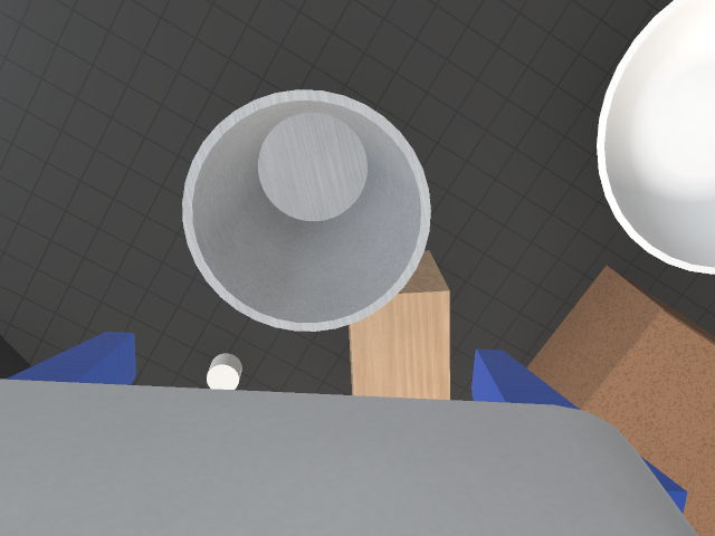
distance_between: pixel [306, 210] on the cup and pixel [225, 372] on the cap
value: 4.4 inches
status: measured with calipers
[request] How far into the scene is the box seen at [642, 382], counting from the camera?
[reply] approx. 14.3 inches
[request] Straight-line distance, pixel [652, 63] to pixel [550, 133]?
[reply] approx. 2.6 inches
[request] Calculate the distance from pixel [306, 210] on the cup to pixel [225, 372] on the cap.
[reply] 4.4 inches
